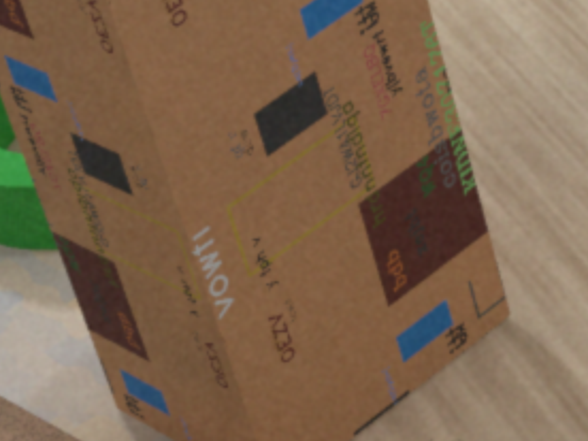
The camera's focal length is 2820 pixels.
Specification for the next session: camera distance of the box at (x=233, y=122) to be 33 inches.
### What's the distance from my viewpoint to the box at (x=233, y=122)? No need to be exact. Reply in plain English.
It's roughly 27 inches from the lens.

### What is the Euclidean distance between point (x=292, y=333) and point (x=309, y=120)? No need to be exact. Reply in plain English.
Just about 2 inches.

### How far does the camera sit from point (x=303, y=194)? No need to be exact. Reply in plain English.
28 inches.

